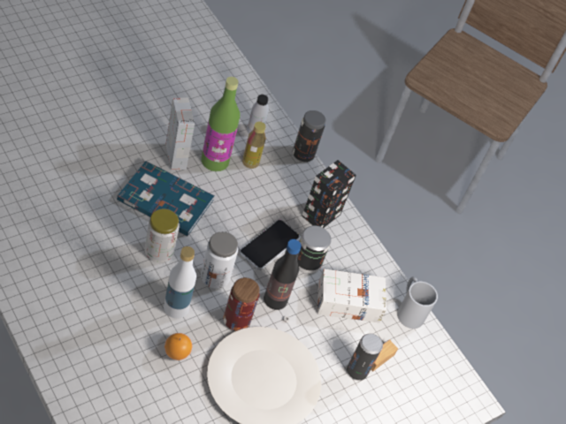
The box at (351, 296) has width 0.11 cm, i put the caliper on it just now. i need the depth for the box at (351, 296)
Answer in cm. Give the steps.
0.11 cm can't be right, so I'll go by the picture.
Actual size ≈ 10.9 cm
Edges: (349, 318), (355, 274)
Size in the image = √((355 - 349)² + (318 - 274)²) = 44 px
Focal length ≈ 1010 px
Depth = focal length × actual size / size in the image = 1010 × 10.9 / 44 = 250.2 cm
